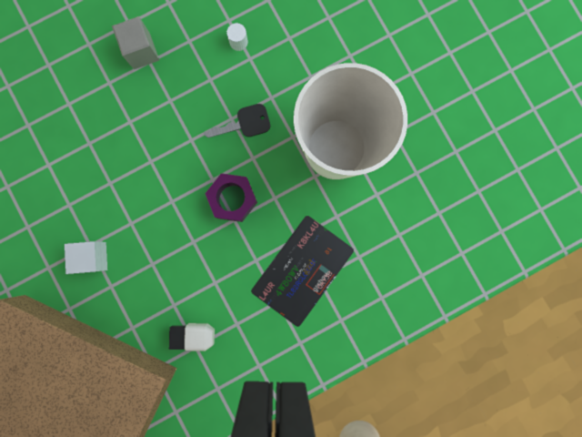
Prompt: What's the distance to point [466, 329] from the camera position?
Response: 103.7 centimeters

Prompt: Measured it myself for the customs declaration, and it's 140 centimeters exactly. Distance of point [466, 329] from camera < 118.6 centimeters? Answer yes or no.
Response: no

